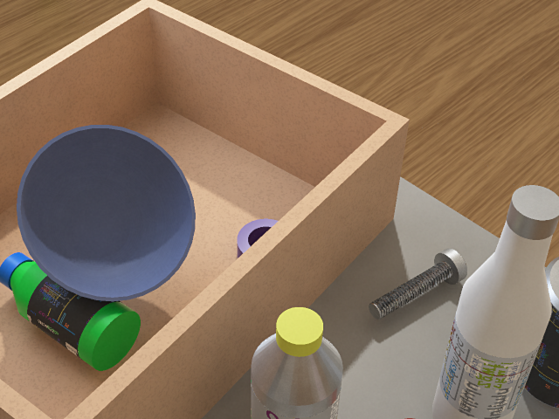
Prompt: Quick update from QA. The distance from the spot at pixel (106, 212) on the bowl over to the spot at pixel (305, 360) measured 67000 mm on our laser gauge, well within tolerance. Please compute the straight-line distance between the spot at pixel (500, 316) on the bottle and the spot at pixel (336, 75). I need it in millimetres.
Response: Approx. 1754 mm

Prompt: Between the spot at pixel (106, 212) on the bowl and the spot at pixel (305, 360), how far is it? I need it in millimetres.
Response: About 253 mm, going by the photo. Is 67000 mm a typo?

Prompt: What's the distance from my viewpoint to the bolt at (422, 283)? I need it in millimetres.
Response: Approx. 781 mm

